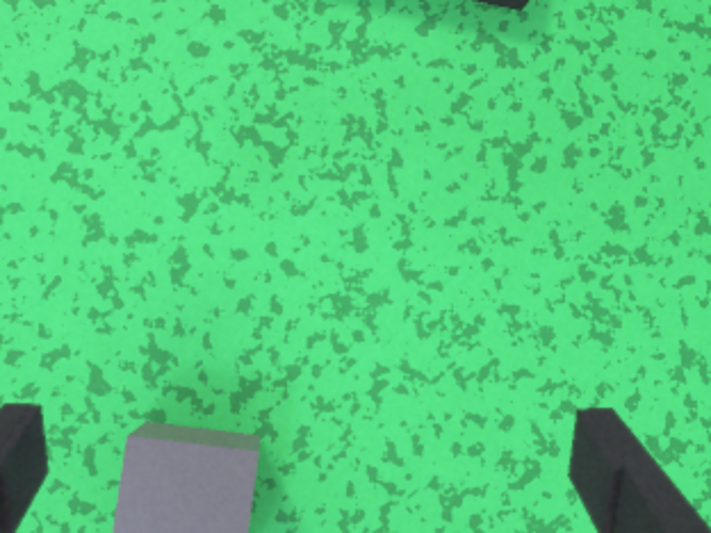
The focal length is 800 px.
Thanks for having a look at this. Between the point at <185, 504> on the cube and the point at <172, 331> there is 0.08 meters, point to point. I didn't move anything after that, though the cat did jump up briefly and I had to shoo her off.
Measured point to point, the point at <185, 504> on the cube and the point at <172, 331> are 0.08 meters apart.
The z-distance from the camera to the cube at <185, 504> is 0.29 meters.
